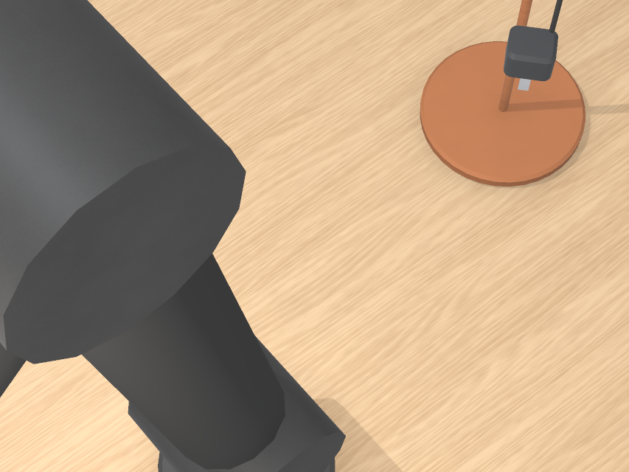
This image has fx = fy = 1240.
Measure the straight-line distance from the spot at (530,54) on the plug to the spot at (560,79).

About 0.445 m.

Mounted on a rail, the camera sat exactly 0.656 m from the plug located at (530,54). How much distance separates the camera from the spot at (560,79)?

The depth is 1.055 m.

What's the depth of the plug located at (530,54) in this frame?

I'll go with the given 0.656 m.

